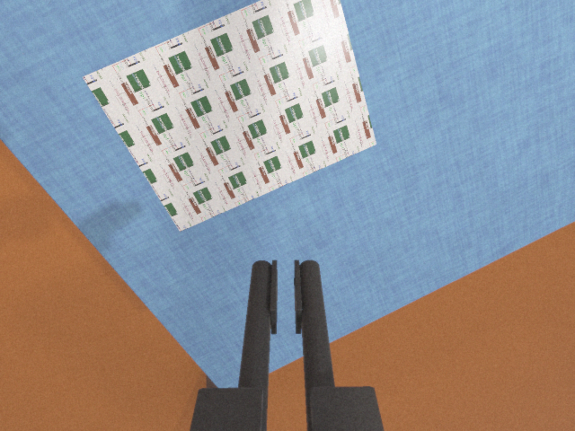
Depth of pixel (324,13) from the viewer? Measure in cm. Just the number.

37.8

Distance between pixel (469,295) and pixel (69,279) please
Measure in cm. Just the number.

201.2

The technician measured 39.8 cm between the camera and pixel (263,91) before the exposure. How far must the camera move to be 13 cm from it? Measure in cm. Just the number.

26.8

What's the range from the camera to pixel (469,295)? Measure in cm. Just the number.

187.2

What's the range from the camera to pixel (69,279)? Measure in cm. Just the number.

134.5

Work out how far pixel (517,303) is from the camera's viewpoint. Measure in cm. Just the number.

198.6

